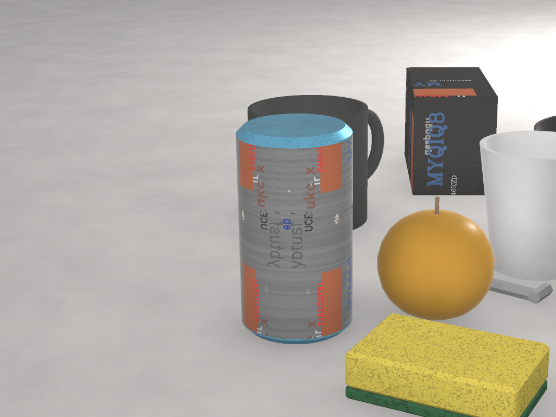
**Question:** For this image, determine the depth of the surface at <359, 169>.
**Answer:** 78.8 cm

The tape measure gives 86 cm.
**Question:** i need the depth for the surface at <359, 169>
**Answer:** 86 cm

